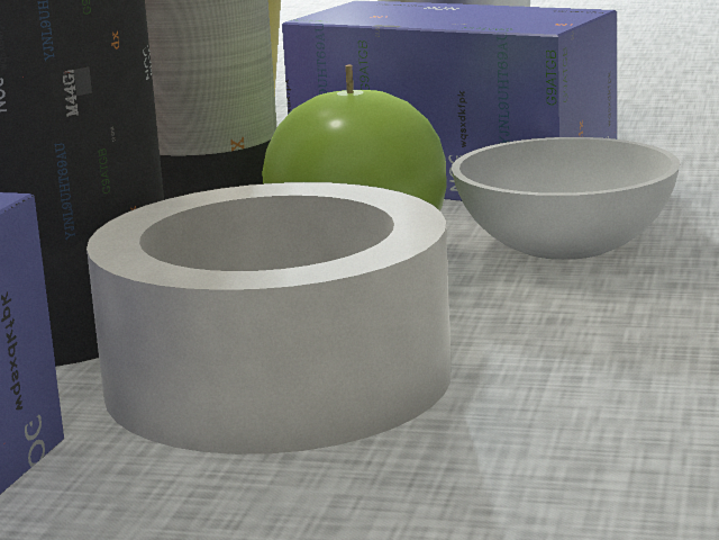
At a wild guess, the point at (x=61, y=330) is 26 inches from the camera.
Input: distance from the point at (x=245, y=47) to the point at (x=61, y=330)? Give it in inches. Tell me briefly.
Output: They're about 5.8 inches apart.
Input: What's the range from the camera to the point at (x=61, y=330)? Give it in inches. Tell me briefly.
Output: Somewhere near 19.3 inches.
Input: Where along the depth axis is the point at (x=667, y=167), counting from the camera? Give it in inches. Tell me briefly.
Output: I'd say 22.8 inches.
